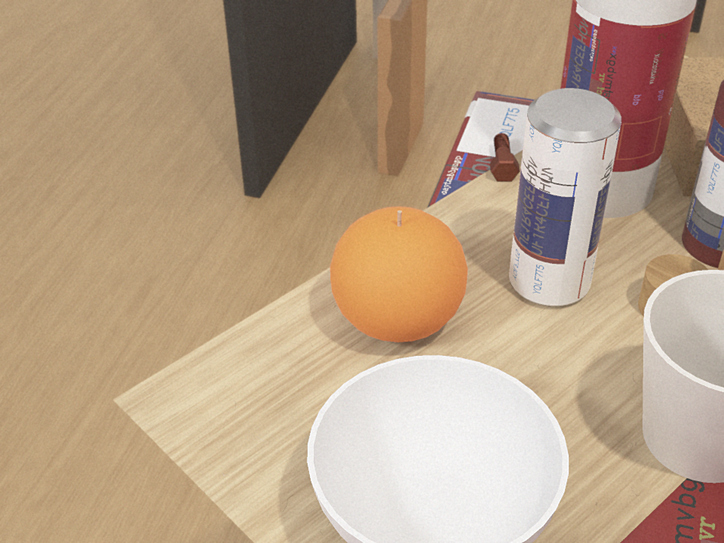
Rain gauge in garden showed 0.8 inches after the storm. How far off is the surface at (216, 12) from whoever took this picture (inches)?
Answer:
110.1 inches
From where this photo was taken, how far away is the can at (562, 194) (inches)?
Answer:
23.4 inches
